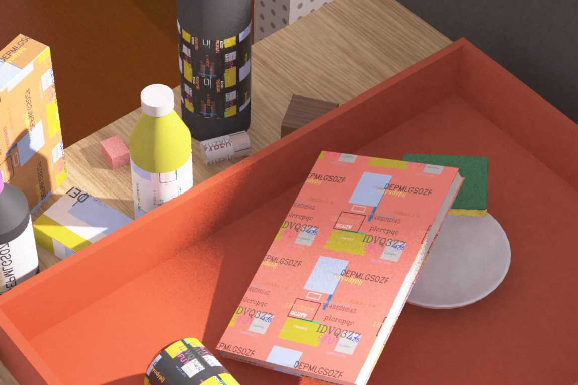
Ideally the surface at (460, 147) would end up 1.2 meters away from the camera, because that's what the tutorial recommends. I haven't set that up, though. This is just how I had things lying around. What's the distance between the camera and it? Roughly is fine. 1.5 meters.
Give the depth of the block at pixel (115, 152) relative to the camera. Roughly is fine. 1.5 meters.
